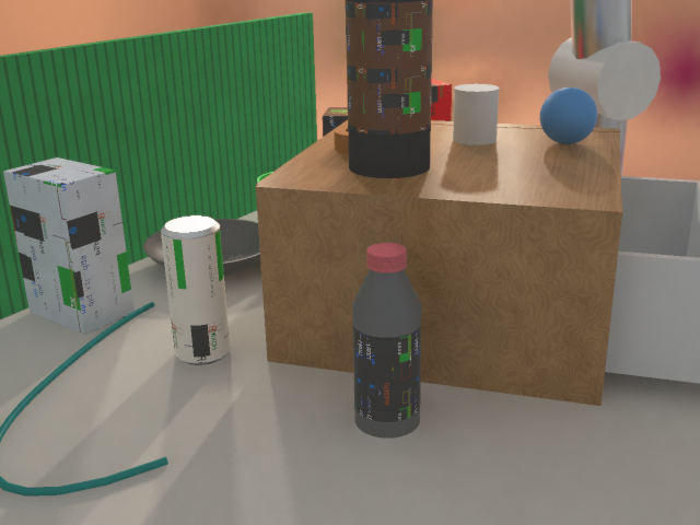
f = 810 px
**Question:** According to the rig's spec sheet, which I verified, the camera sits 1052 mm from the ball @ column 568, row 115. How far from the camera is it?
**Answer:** 1052 mm

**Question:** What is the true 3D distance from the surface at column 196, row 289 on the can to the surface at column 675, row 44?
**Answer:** 4757 mm

